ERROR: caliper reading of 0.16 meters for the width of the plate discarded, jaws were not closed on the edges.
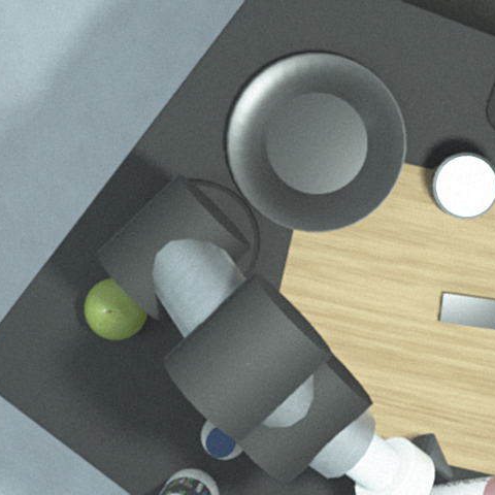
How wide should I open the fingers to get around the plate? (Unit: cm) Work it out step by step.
Distance from the camera ≈ 140.7 cm
Opposite edges: (227, 142), (405, 142)
Span in pixels = 405 - 227 = 178 px
Focal length ≈ 1320 px
Physical span = distance from the camera · span in pixels / focal length = 140.7 · 178 / 1320 = 19.0 cm
